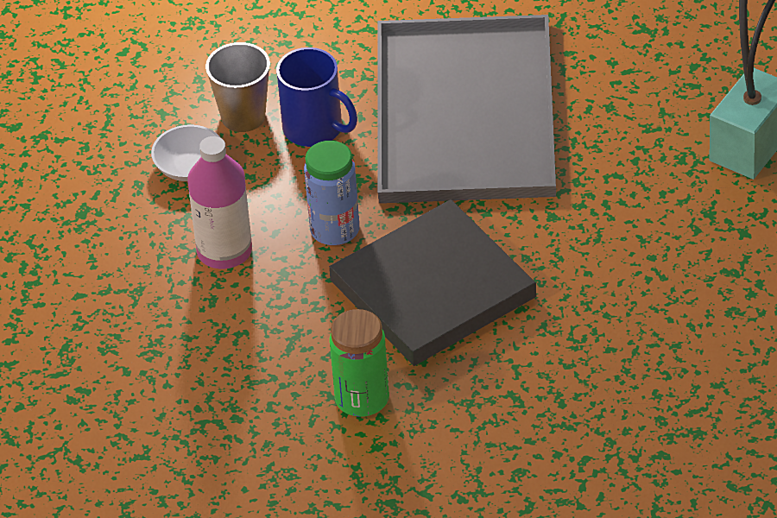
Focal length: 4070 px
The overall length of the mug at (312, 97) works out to 12 centimeters.
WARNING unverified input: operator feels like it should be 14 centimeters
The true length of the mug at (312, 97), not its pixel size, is 12 centimeters.
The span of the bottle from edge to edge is 7 centimeters.
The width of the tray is 22 centimeters.
